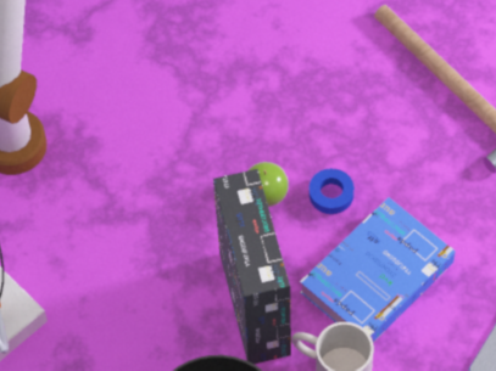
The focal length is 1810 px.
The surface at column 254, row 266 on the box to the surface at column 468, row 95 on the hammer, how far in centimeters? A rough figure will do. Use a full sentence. The segment joining the surface at column 254, row 266 on the box and the surface at column 468, row 95 on the hammer has a length of 50 centimetres.
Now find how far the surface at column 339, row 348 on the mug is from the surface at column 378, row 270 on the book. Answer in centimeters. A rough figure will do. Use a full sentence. From the surface at column 378, row 270 on the book to the surface at column 339, row 348 on the mug it is 11 centimetres.
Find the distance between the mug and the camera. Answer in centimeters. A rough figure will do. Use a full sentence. The mug has a depth from the camera of 235 centimetres.
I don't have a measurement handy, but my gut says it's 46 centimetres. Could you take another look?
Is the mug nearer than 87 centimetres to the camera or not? No.
